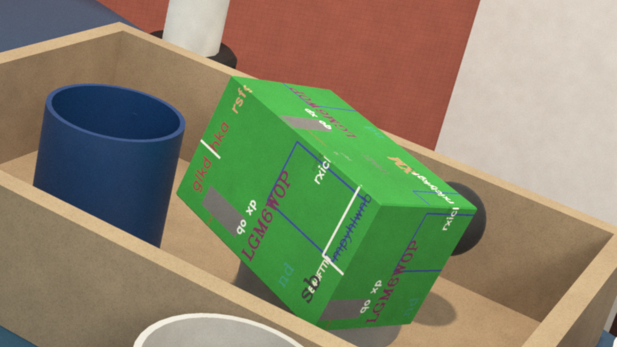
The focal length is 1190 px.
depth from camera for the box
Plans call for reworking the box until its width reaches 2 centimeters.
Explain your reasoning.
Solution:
True size: about 13.9 cm
Endpoints: (210, 120), (427, 294)
Size in pixels = sqrt((427 - 210)^2 + (294 - 120)^2) = 278 px
Distance from the camera = focal length * true size / size in pixels = 1190 * 13.9 / 278 = 59.5 cm
